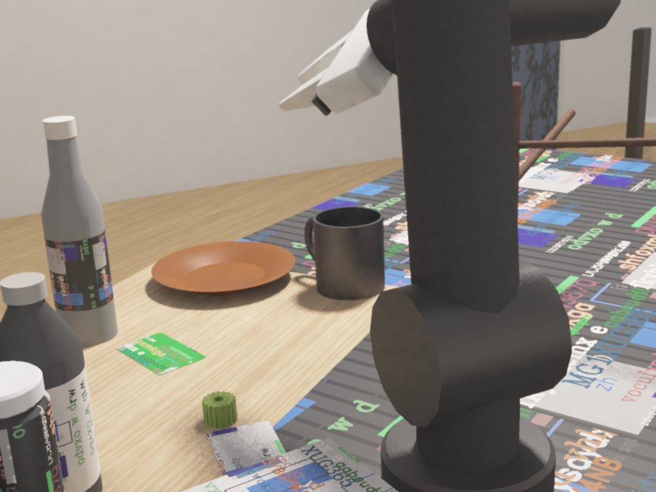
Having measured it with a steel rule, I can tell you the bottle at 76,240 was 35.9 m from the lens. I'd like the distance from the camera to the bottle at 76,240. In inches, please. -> It looks closer to 35.9 inches, so I'd double-check that 35.9 m.
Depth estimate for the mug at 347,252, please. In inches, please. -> 40 inches
